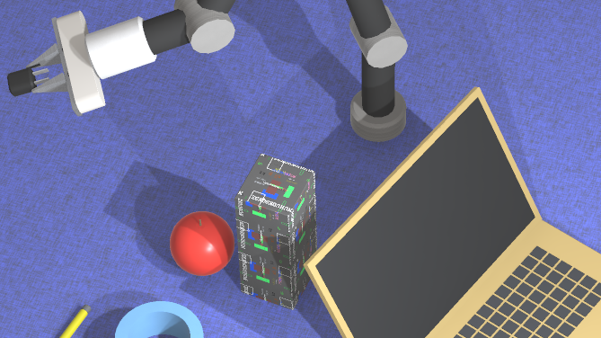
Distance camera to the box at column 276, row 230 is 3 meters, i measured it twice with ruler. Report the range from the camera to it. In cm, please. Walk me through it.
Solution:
Depth ≈ 300.0 cm (given)
There's nothing to calculate: the depth is 300.0 cm.
